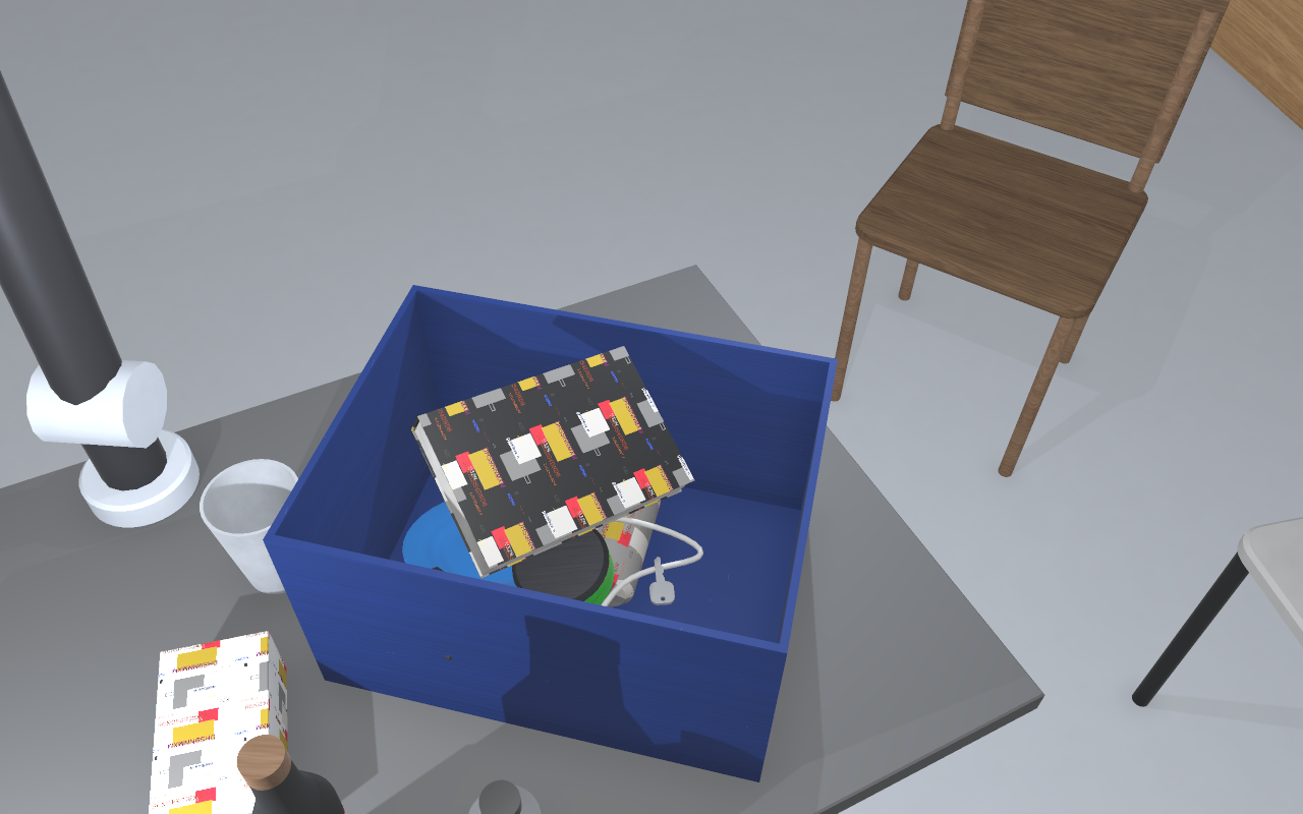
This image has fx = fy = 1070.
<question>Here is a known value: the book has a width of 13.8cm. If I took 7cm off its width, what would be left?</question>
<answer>6.8cm</answer>
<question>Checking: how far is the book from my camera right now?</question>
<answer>87.3cm</answer>
